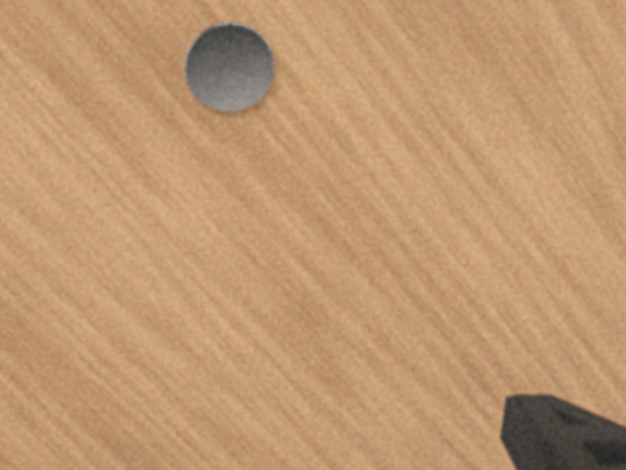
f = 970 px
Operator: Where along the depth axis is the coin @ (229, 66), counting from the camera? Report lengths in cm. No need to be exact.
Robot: 20 cm
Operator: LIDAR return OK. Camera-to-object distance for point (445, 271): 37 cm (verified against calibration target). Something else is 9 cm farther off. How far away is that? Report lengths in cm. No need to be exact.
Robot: 46 cm
